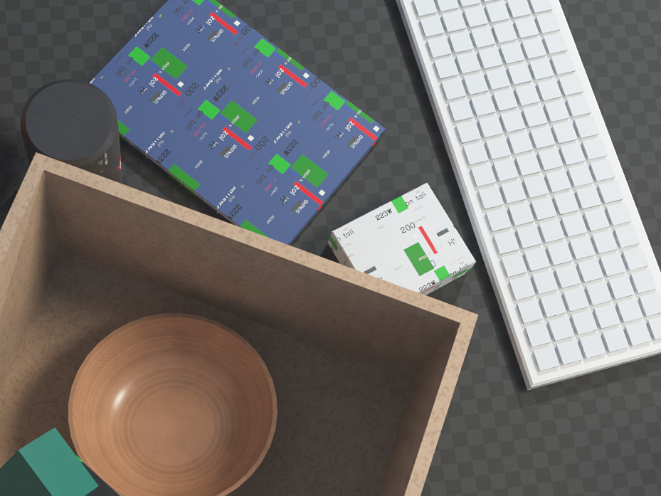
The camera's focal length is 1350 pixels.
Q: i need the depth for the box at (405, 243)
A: Approx. 1.021 meters.
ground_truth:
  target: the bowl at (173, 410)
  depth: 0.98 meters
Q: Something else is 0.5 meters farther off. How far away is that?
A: 1.48 meters.
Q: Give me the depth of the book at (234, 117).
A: Approx. 1.056 meters.
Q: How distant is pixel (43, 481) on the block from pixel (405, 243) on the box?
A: Approx. 0.342 meters.
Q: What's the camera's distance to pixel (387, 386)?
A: Approx. 1.012 meters.
